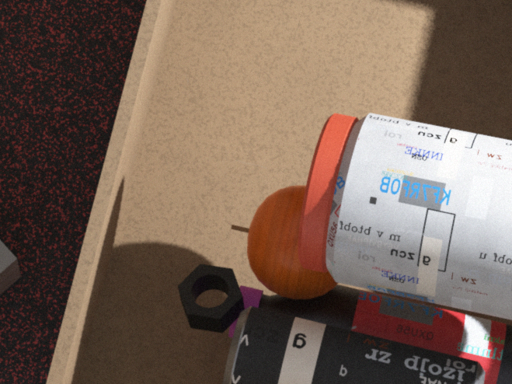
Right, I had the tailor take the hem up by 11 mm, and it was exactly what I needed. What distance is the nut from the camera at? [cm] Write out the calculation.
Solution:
Real size ≈ 3.3 cm
Edge pixels: (183, 308), (240, 288)
Apparent size = √((240 − 183)² + (308 − 288)²) = 60 px
Focal length ≈ 1990 px
Depth = focal length × real size ÷ apparent size = 1990 × 3.3 ÷ 60 = 109.5 cm
